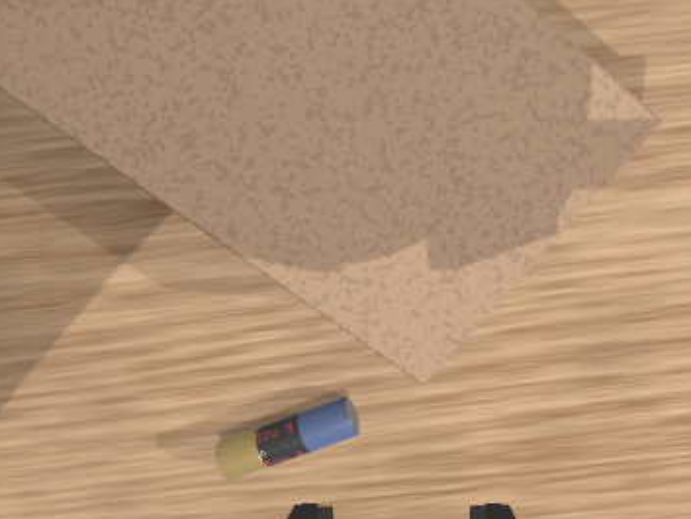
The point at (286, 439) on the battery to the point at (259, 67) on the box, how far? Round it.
0.14 m
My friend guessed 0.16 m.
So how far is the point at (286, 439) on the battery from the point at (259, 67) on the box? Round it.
0.14 m
